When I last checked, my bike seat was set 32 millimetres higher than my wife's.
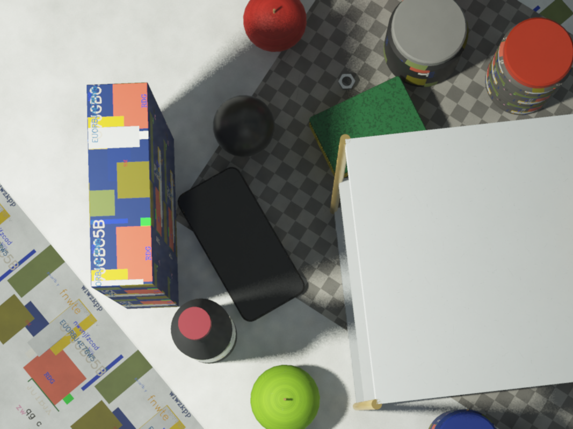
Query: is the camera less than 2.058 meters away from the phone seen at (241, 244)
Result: Yes.
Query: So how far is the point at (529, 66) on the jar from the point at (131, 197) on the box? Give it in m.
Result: Around 0.437 meters.
